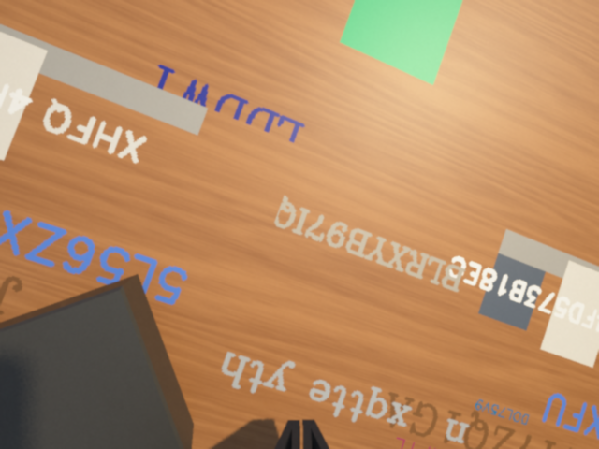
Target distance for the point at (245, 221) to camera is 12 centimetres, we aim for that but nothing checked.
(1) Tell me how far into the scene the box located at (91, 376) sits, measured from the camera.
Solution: 11.4 centimetres
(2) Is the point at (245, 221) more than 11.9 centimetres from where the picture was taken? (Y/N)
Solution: Y
